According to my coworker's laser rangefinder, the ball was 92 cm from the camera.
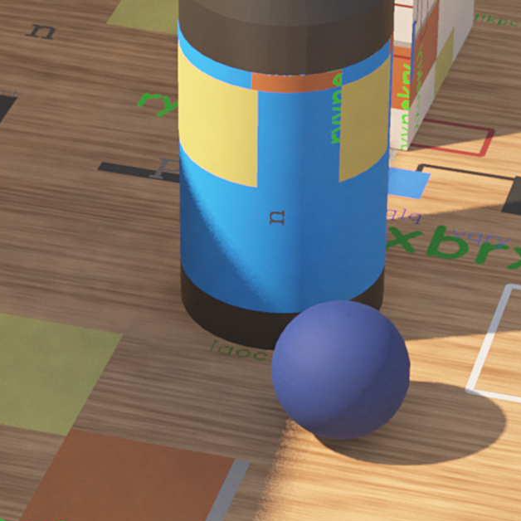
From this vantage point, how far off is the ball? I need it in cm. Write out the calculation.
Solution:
Depth = 92.0 cm (as stated)
There's nothing to calculate: the depth is 92.0 cm.
